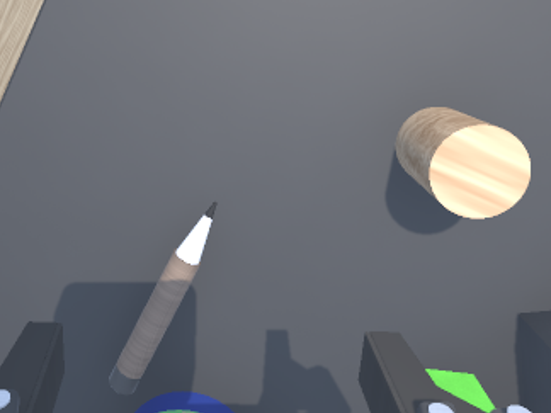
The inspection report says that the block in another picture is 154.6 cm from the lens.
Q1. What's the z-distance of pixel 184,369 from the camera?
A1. approximately 30.6 cm

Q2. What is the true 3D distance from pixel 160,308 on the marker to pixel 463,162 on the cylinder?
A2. approximately 15 cm

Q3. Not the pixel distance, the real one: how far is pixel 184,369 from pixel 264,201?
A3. approximately 9.8 cm

